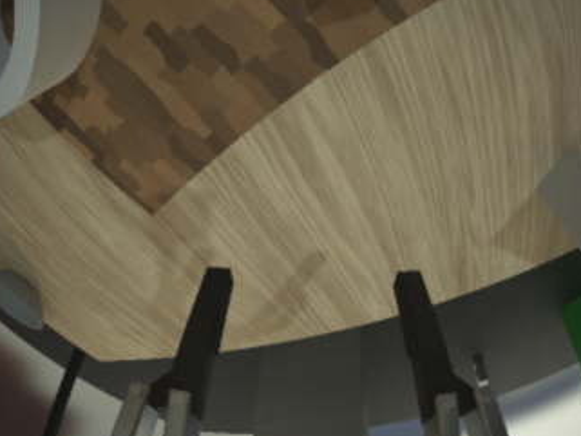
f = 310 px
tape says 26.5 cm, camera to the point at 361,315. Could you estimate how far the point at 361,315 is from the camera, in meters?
0.265
